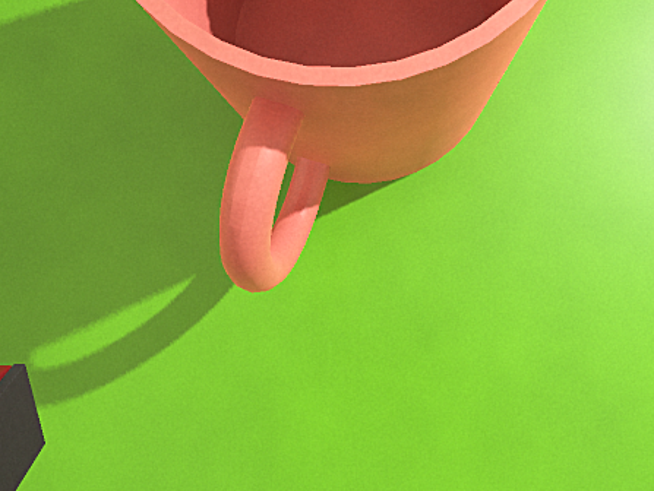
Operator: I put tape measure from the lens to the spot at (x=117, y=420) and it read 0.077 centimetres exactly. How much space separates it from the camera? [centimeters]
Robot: Roughly 21.2 centimetres. The 0.077 centimetres figure must have the wrong number or unit.
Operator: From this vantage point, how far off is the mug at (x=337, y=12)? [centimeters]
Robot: About 20.8 centimetres
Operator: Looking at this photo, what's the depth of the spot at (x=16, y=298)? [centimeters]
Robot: About 21.7 centimetres
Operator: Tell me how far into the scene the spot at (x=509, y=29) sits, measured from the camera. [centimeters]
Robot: About 10.3 centimetres
